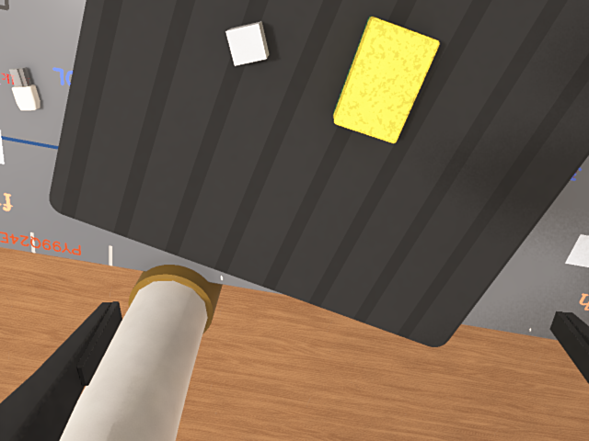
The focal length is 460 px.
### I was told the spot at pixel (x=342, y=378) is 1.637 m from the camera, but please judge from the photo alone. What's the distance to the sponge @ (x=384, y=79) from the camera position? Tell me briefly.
0.367 m from the camera.

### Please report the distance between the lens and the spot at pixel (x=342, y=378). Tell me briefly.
Maybe 1.414 m.

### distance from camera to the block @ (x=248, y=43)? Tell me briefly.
Roughly 0.359 m from the viewpoint.

